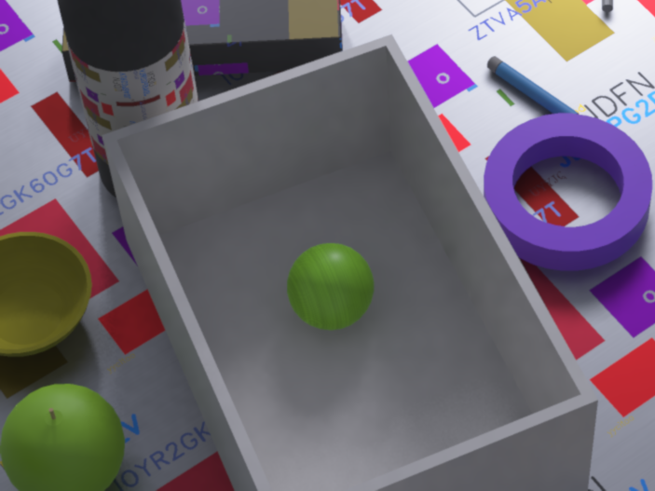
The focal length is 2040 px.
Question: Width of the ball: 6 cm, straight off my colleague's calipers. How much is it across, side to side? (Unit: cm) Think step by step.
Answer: Actual size ≈ 6.0 cm (from the question)
So the width is 6.0 cm.
